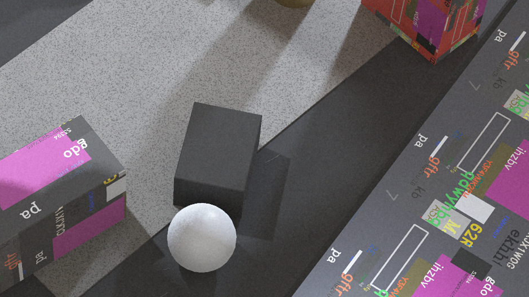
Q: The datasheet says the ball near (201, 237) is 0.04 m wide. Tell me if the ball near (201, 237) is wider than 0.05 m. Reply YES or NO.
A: NO.
